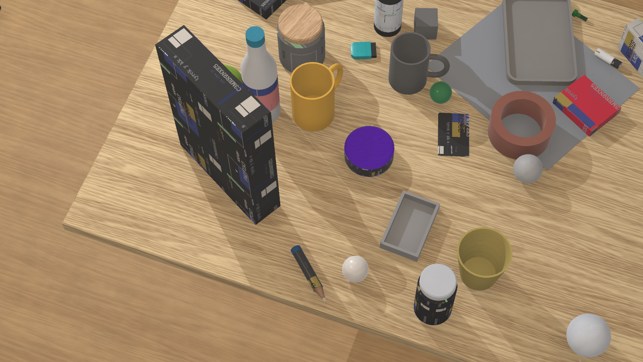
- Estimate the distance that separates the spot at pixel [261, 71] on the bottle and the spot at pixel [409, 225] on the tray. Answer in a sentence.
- Going straight from the spot at pixel [261, 71] on the bottle to the spot at pixel [409, 225] on the tray covers 35 centimeters.
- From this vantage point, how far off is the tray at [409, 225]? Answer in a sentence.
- The depth of the tray at [409, 225] is 183 centimeters.
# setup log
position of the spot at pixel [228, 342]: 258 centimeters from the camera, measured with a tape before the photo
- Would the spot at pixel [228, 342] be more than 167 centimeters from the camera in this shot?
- Yes.
